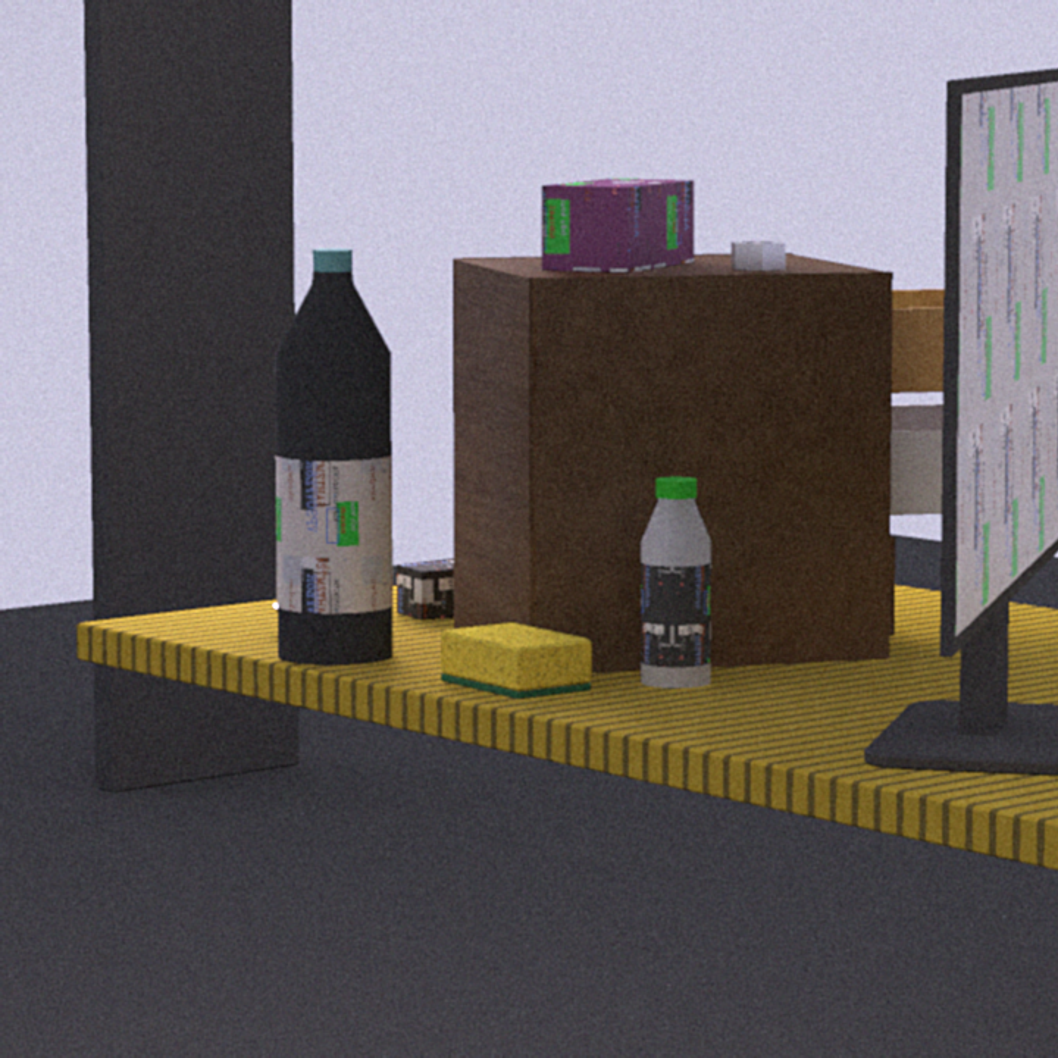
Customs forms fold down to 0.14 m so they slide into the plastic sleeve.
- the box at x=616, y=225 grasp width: 0.07 m
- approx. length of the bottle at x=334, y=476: 0.31 m
